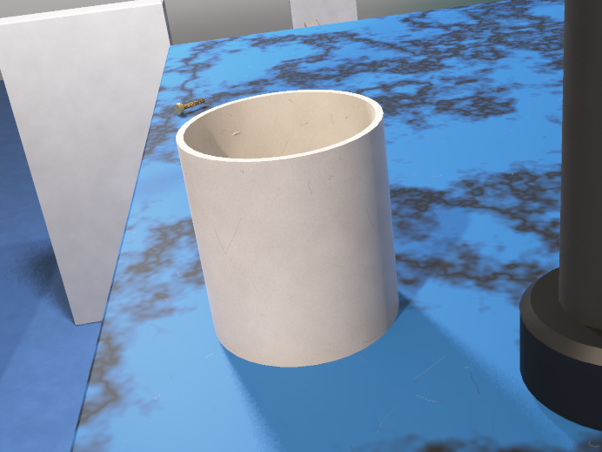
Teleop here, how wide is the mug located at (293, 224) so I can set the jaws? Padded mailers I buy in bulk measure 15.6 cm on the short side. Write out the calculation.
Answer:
Distance from the camera ≈ 32.6 cm
Edge pixels: (196, 240), (391, 217)
Apparent span = √((391 − 196)² + (240 − 217)²) = 196 px
Focal length ≈ 770 px
Real span = distance from the camera × apparent span / focal length = 32.6 × 196 / 770 = 8.3 cm
